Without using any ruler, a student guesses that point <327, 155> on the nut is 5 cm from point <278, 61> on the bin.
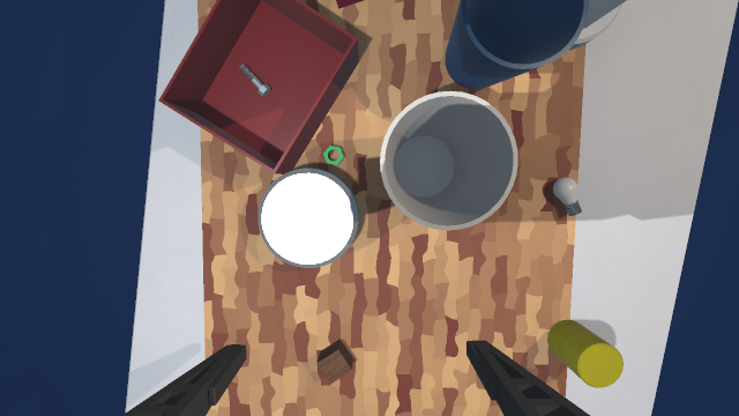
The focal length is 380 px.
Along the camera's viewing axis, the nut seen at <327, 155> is 34 cm out.
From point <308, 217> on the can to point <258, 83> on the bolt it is 13 cm.
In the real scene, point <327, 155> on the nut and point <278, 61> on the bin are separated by 9 cm, point to point.
